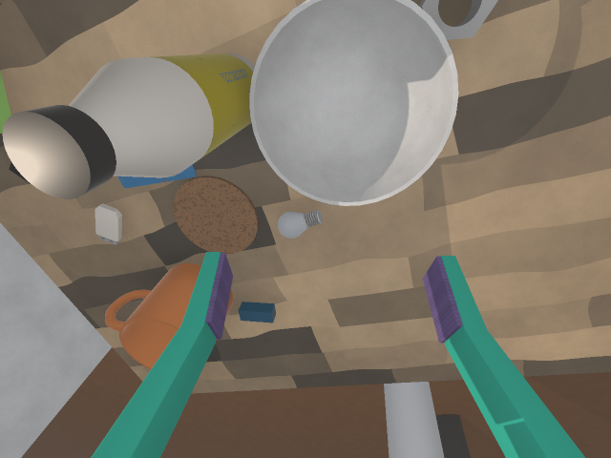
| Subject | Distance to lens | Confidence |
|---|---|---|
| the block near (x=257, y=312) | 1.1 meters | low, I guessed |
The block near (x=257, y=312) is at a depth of 0.363 meters.
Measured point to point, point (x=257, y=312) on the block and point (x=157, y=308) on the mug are 0.111 meters apart.
